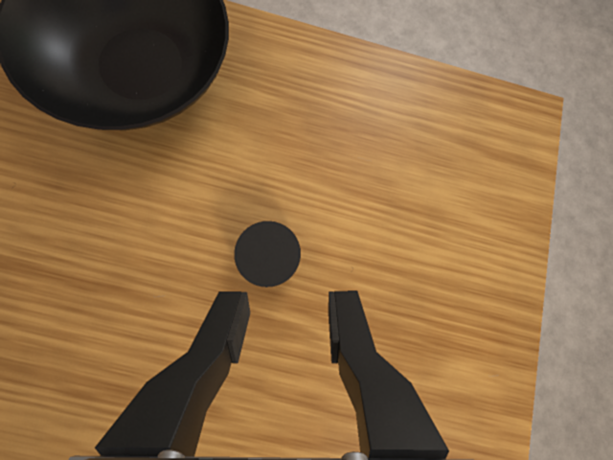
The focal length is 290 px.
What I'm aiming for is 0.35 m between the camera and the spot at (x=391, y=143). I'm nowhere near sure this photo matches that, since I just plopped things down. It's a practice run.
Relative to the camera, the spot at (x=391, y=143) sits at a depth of 0.303 m.
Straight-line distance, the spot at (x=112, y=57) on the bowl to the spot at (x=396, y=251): 0.339 m.
